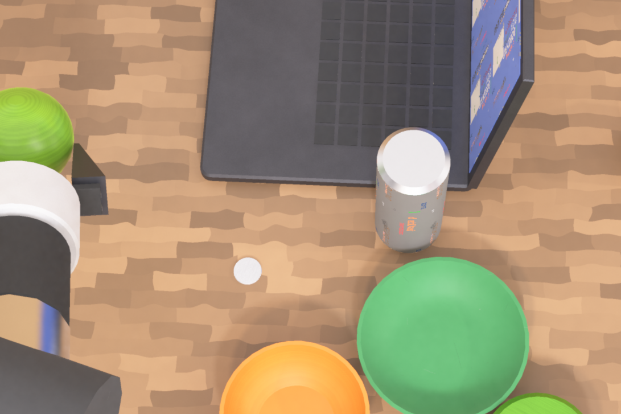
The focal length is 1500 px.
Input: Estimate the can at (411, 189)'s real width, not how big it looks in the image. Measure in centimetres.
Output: 5.1 cm.
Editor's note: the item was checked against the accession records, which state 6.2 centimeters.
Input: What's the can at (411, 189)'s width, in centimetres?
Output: 6.2 cm.
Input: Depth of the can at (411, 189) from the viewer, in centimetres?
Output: 130.4 cm.
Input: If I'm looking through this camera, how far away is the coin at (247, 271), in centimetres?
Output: 144.3 cm.
